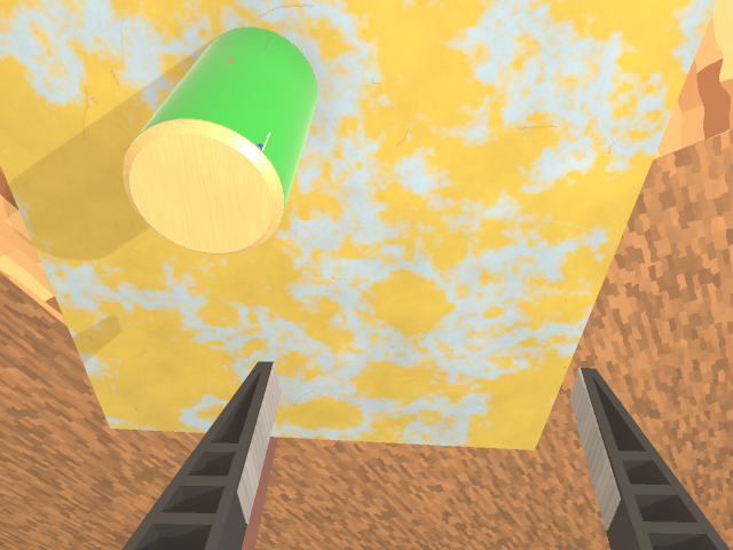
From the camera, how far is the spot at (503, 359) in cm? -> Approximately 47.7 centimeters.
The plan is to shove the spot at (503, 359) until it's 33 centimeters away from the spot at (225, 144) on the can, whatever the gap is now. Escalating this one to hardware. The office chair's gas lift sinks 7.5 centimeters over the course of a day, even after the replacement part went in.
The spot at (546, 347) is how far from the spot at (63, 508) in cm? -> Approximately 237.5 centimeters.
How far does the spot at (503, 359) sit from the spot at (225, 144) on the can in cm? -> Approximately 32.6 centimeters.
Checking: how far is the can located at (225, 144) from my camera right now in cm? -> Approximately 22.7 centimeters.
